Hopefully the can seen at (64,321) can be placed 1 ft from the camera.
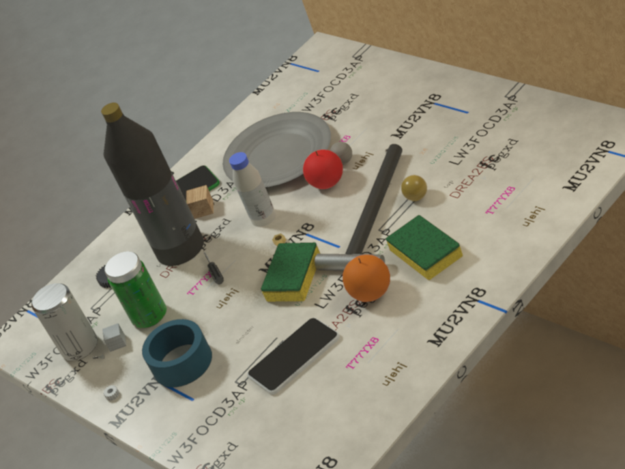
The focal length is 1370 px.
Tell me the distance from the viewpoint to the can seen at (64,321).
7.1 ft.

